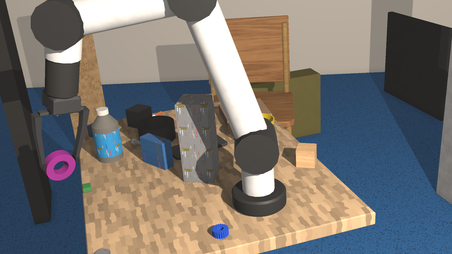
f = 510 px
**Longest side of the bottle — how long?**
144 mm

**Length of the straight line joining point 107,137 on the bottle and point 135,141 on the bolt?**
124 mm

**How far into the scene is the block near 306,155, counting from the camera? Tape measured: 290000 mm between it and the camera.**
About 1200 mm, going by the photo. Is 290000 mm a typo?

